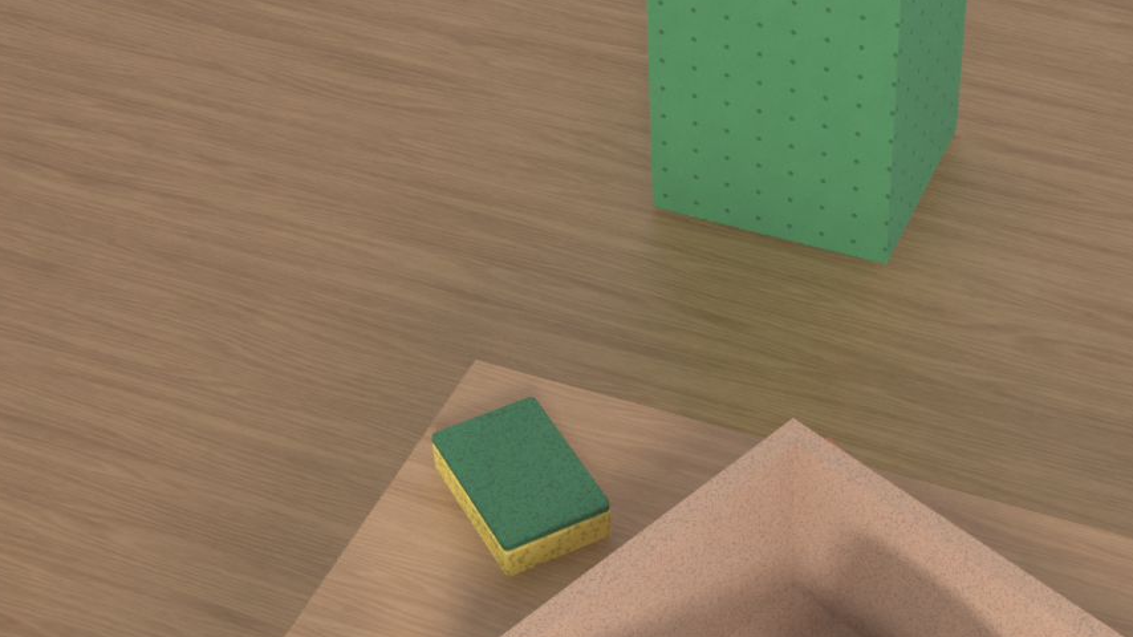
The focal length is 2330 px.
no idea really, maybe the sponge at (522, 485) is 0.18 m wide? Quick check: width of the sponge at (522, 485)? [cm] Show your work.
Distance from the camera: about 138.0 cm
Edges: (469, 518), (572, 451)
Size in the image = sqrt((572 - 469)^2 + (518 - 451)^2) = 123 px
True size = distance from the camera * size in the image / focal length = 138.0 * 123 / 2330 = 7.3 cm
